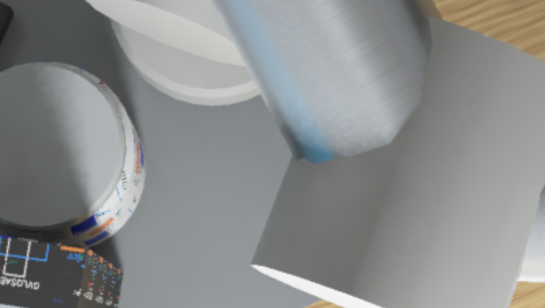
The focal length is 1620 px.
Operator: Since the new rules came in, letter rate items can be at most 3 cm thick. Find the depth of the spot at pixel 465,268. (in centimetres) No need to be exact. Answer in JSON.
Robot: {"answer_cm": 51}
